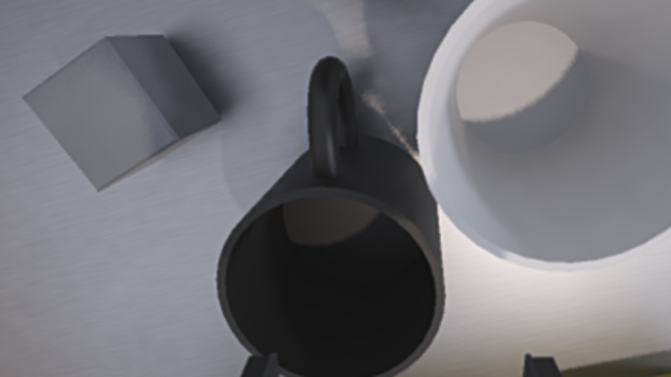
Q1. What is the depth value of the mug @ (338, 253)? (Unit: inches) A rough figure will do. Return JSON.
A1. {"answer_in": 9}

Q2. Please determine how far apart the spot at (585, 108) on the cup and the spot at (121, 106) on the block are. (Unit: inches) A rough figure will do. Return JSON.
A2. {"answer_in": 7}

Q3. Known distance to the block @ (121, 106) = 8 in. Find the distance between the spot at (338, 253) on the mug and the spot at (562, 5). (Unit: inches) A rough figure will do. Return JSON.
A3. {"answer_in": 6}

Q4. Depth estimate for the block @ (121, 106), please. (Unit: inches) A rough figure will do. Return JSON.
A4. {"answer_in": 8}

